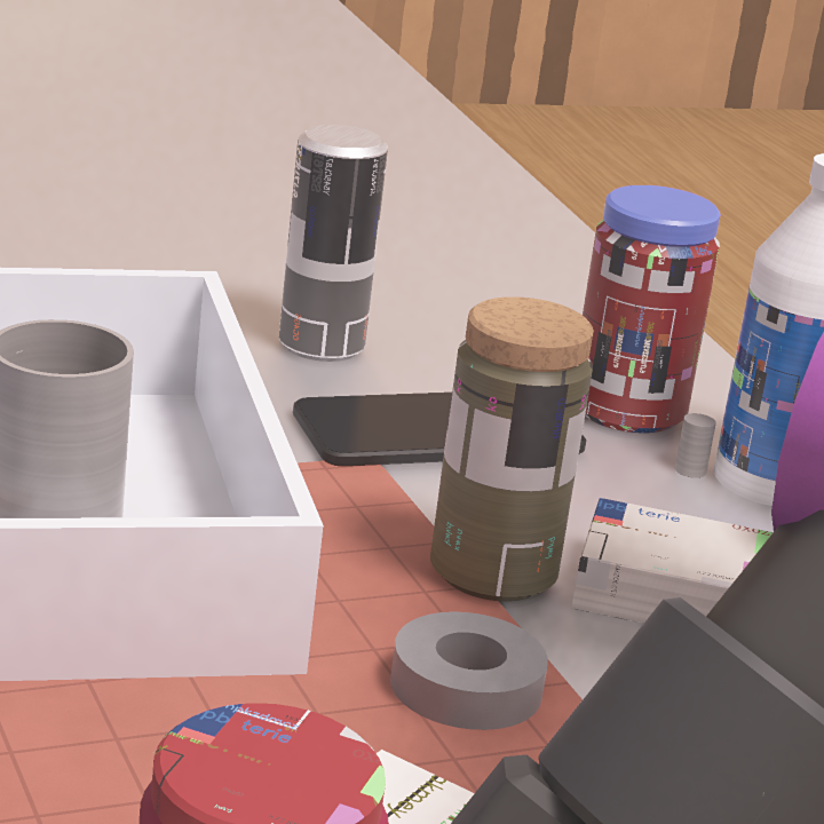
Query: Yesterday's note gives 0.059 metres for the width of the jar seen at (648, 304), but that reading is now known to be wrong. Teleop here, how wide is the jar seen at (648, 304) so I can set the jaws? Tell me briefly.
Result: Just about 0.068 metres.
